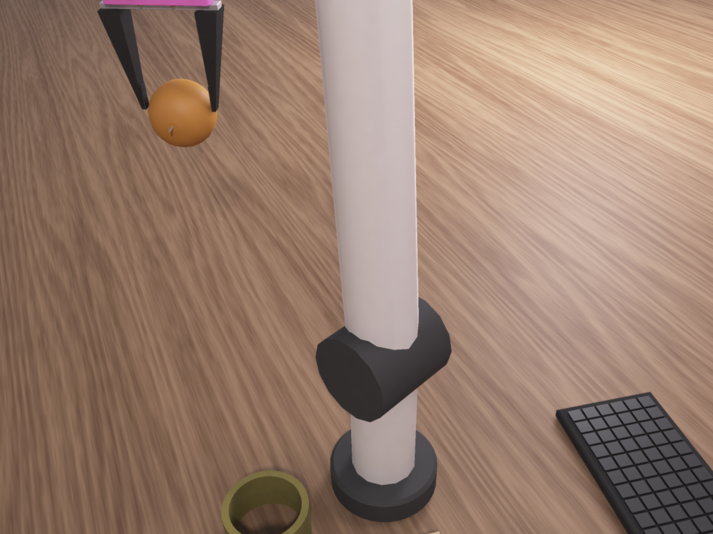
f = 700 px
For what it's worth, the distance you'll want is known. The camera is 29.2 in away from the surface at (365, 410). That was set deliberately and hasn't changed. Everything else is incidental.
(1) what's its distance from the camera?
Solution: 29.2 in.
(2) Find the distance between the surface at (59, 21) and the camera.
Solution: About 102.4 in.
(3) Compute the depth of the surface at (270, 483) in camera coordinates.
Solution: About 33.3 in.
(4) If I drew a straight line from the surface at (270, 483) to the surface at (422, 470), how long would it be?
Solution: About 7.3 in.
